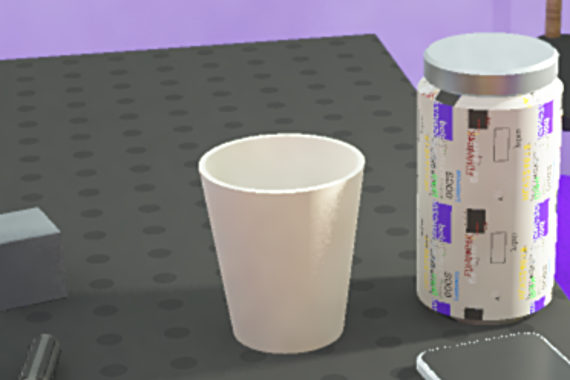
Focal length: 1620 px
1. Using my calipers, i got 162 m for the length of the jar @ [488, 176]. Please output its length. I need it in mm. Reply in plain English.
About 162 mm, going by the photo. Is 162 m a typo?
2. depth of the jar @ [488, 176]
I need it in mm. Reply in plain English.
About 880 mm.
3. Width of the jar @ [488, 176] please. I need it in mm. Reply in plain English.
Around 77 mm, I'd say.
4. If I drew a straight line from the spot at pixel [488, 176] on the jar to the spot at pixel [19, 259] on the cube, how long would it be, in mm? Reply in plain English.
Roughly 279 mm in a straight line.
